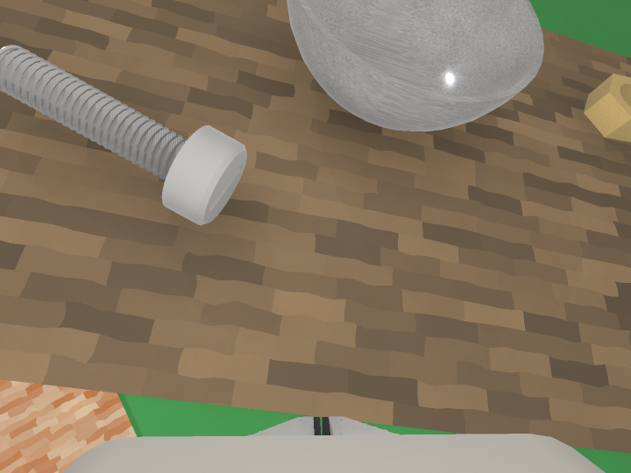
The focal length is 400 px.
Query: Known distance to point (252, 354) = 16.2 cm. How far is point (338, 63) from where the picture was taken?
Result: That's 17 cm.
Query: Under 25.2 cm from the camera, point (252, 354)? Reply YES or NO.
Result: YES
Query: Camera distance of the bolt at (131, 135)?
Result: Depth: 15.9 cm.
